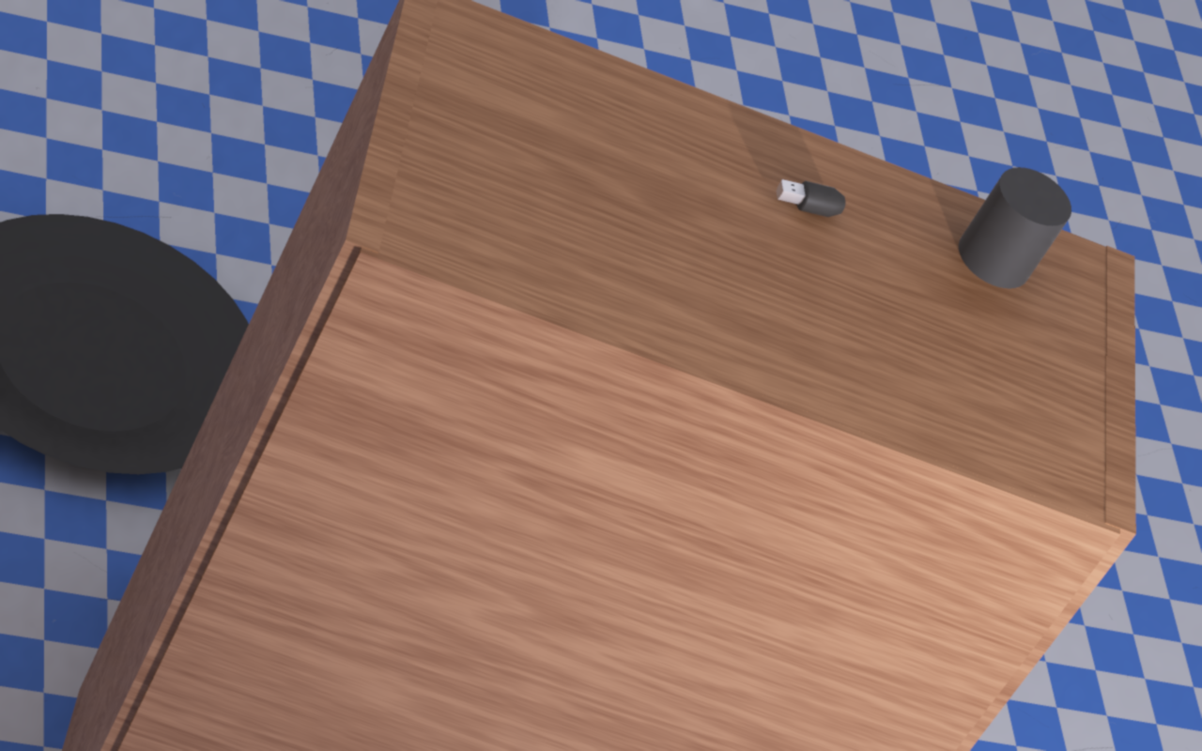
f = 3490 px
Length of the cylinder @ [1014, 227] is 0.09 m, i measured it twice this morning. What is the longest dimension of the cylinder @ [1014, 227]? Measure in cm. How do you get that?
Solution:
Physical size = 9.0 cm (as stated)
No estimate is needed, so the answer is 9.0 cm.
